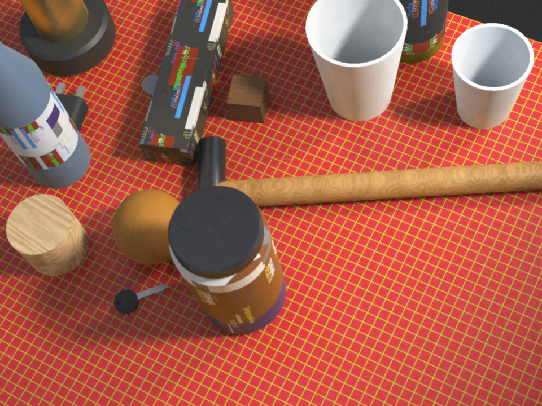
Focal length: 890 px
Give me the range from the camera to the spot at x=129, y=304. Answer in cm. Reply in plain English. The distance from the camera to the spot at x=129, y=304 is 79 cm.
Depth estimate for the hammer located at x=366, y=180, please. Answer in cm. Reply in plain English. The z-distance from the camera to the hammer located at x=366, y=180 is 79 cm.
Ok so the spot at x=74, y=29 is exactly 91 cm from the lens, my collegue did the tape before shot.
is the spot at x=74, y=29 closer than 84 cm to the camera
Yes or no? no
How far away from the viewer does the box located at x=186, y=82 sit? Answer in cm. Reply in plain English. Relative to the camera, the box located at x=186, y=82 sits at a depth of 88 cm.
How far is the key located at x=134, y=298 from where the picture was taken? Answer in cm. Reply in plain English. Along the camera's viewing axis, the key located at x=134, y=298 is 82 cm out.
